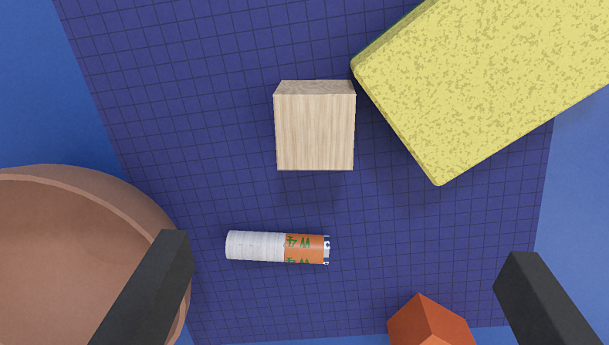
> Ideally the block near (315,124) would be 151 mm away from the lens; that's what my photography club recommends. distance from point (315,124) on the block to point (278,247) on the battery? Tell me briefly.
90 mm
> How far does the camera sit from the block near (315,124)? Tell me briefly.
That's 159 mm.
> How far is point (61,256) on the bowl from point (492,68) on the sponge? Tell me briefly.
Just about 280 mm.
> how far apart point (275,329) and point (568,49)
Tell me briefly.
Around 250 mm, point to point.
